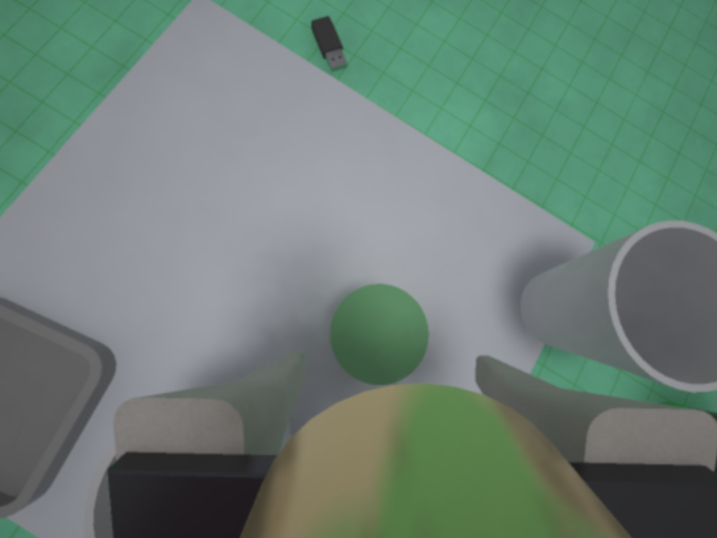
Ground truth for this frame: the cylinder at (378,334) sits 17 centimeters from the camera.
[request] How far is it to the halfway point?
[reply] 8.5 centimeters
